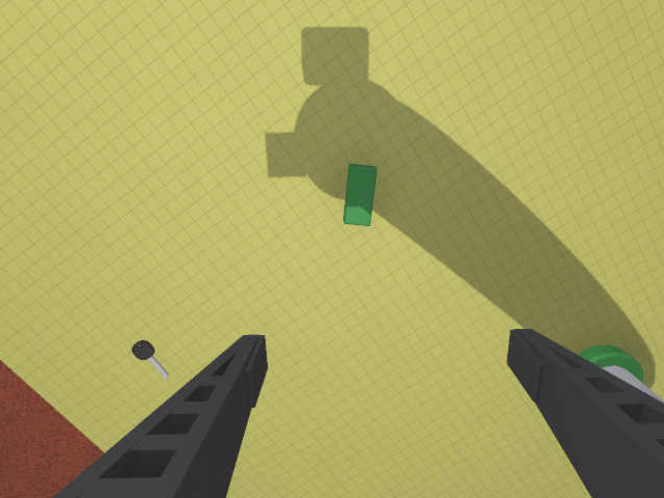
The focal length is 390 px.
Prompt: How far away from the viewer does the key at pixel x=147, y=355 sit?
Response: 463 millimeters

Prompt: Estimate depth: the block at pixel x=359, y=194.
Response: 381 millimeters

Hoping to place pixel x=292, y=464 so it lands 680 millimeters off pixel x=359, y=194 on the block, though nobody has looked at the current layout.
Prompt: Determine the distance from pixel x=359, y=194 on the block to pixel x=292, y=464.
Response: 369 millimeters

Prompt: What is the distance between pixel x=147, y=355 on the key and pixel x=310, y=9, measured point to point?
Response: 408 millimeters

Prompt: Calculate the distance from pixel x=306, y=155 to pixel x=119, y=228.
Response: 213 millimeters

